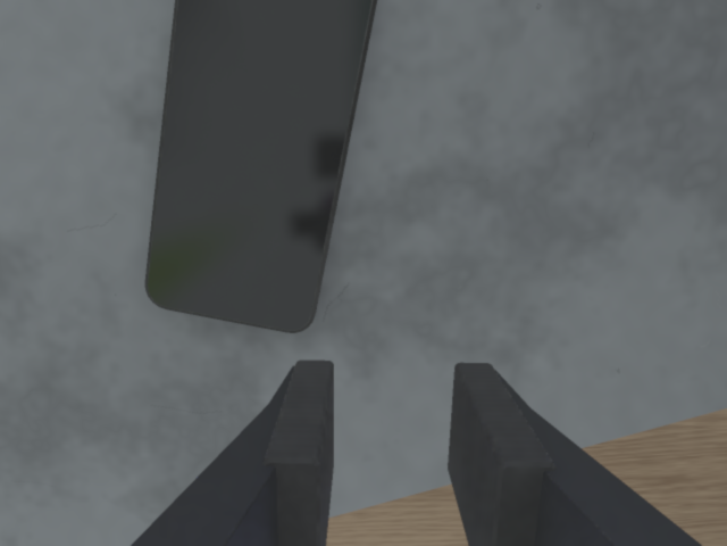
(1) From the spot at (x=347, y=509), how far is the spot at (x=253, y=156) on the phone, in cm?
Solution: 17 cm
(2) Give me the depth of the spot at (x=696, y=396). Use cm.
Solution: 22 cm
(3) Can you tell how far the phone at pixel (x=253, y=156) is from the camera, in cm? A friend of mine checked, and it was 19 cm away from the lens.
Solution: 19 cm
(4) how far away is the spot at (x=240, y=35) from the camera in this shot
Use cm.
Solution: 18 cm
